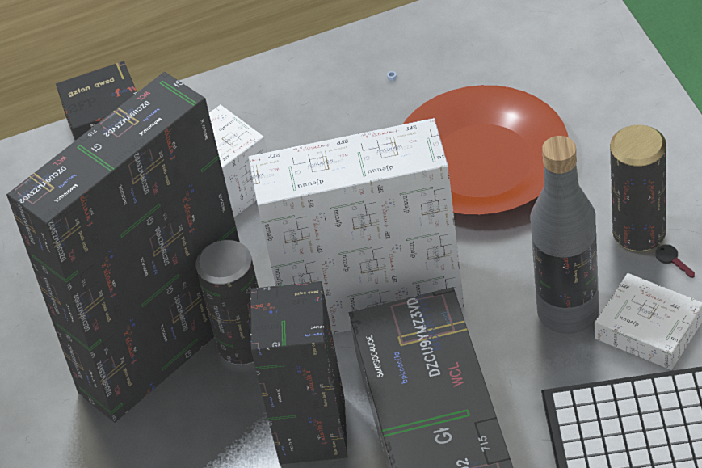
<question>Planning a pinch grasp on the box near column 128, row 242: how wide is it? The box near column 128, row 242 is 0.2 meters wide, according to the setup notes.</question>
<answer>0.2 meters.</answer>
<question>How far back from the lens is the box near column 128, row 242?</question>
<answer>~1.81 meters.</answer>
